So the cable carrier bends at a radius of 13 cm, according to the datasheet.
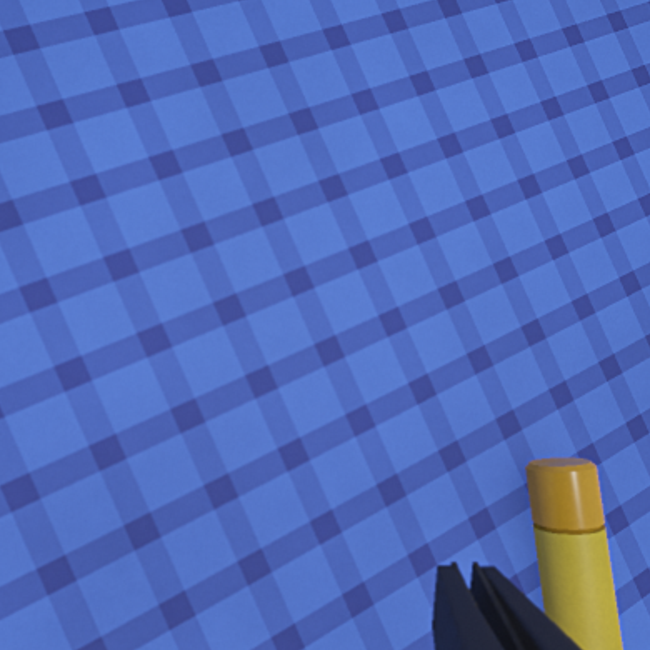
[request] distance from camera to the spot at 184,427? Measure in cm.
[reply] 9.8
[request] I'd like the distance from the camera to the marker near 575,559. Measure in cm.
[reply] 10.6
